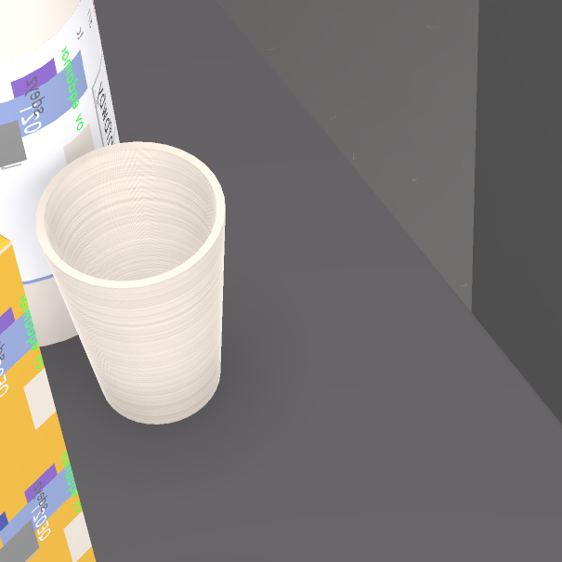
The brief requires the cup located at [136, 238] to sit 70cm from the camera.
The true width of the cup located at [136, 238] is 6cm.
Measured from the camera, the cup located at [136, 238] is 75.6cm away.
